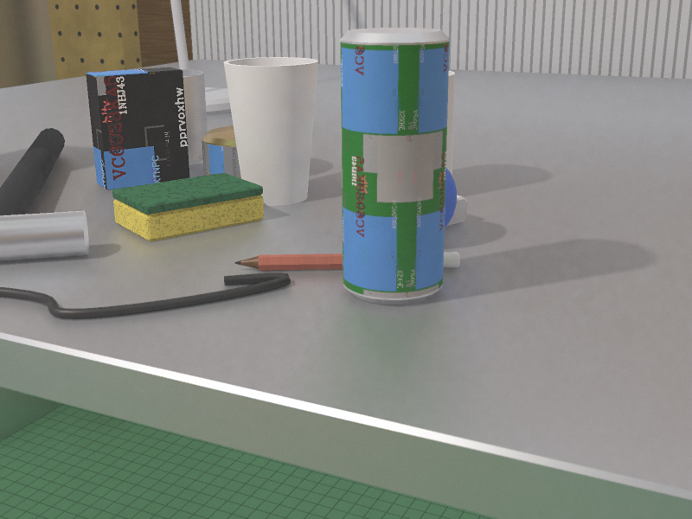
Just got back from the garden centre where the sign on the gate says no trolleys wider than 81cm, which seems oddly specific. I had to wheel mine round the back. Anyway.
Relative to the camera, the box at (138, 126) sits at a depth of 68.3cm.
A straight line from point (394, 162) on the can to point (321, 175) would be 31.8cm long.
